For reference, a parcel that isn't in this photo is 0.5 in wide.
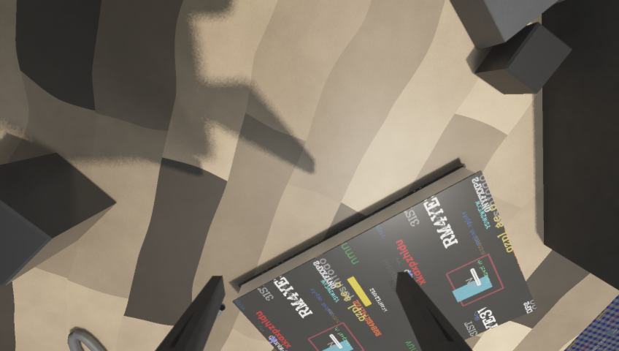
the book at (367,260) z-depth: 6.4 in
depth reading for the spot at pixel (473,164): 6.3 in
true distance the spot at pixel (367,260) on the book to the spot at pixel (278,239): 2.6 in
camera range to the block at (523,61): 4.7 in
